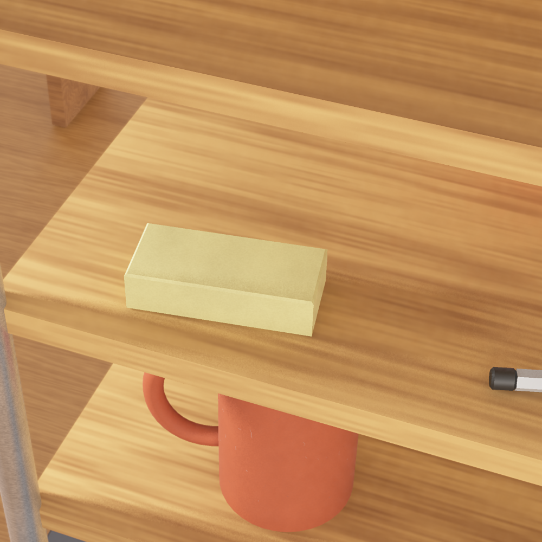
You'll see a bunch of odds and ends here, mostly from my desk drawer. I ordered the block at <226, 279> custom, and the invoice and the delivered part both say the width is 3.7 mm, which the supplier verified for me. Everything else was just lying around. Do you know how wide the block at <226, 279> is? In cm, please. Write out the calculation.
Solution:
3.7 mm can't be right, so I'll go by the picture.
Depth ≈ 48.5 cm
Endpoints: (218, 321), (231, 235)
Size in pixels = √((231 − 218)² + (321 − 235)²) = 87 px
Focal length ≈ 1210 px
True size = depth × size in pixels ÷ focal length = 48.5 × 87 ÷ 1210 = 3.5 cm
